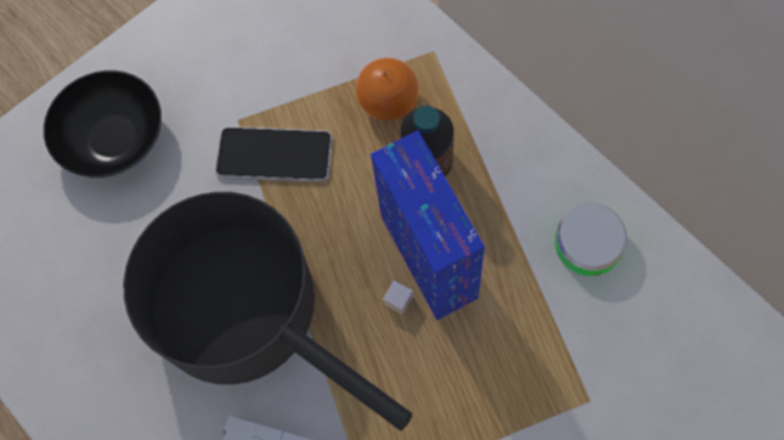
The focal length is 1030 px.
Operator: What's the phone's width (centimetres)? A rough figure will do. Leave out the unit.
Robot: 7
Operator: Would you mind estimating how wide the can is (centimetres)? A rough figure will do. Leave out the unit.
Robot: 9
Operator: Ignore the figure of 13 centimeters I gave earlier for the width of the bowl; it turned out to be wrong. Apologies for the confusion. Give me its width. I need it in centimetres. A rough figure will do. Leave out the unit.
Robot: 14
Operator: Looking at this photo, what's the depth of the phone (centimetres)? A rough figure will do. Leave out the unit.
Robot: 130
